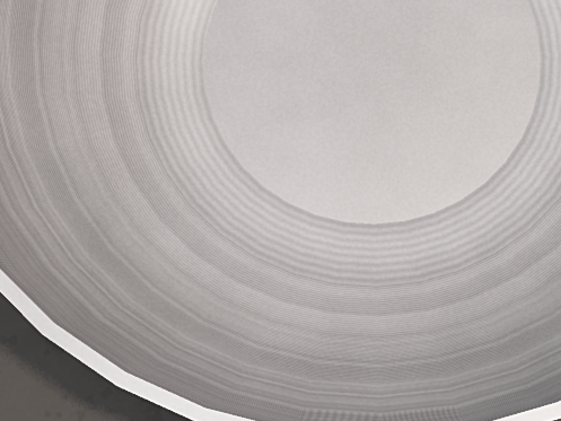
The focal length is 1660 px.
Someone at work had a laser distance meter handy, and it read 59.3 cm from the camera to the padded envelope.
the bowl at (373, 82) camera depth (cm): 39.1
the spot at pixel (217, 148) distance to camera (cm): 38.9
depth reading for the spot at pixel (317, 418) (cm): 33
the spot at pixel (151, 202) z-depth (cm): 37.8
